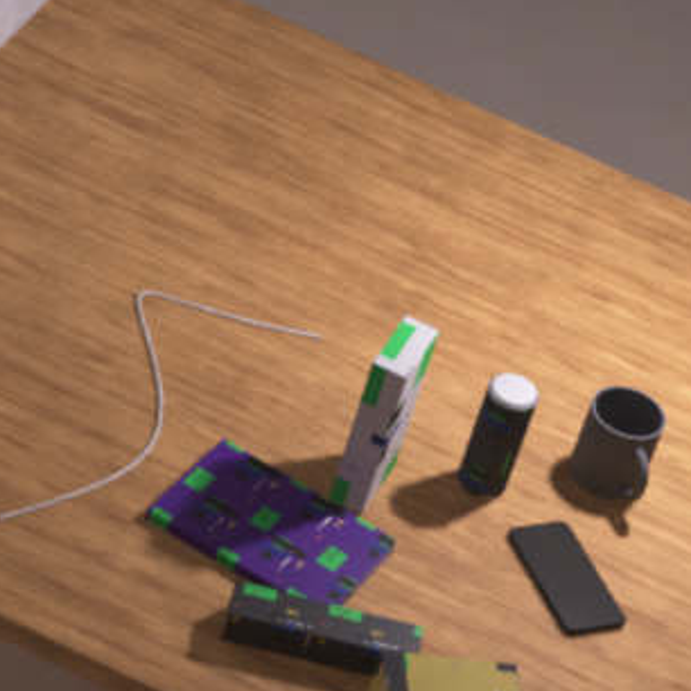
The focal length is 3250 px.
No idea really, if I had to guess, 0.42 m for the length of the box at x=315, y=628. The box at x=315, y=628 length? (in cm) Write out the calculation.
Distance from the camera ≈ 310.3 cm
Endpoints: (230, 610), (398, 652)
Apparent span = √((398 - 230)² + (652 - 610)²) = 173 px
Real span = distance from the camera × apparent span / focal length = 310.3 × 173 / 3250 = 16.5 cm
